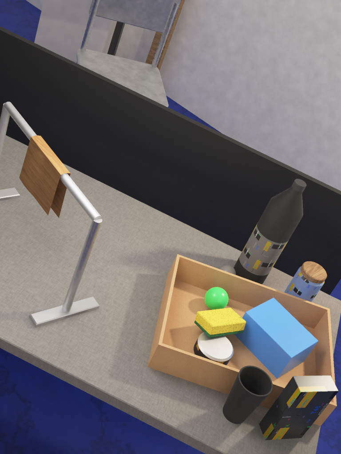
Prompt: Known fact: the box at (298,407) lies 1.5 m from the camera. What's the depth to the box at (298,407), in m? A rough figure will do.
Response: 1.5

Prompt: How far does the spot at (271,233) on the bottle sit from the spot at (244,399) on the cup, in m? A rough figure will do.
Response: 0.5

